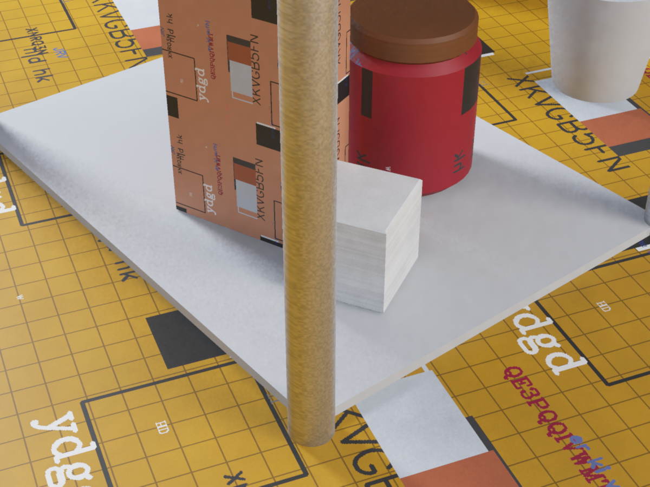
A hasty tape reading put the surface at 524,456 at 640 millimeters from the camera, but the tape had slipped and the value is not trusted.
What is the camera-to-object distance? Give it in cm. Approx. 53.2 centimetres
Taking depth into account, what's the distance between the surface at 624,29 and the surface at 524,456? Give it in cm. Approx. 32.8 centimetres
